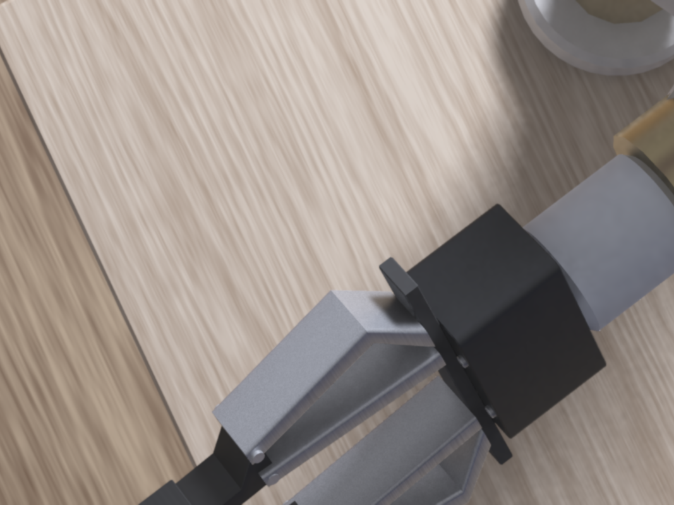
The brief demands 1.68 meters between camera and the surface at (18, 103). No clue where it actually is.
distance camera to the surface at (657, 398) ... 1.34 meters
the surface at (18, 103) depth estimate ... 2.3 meters
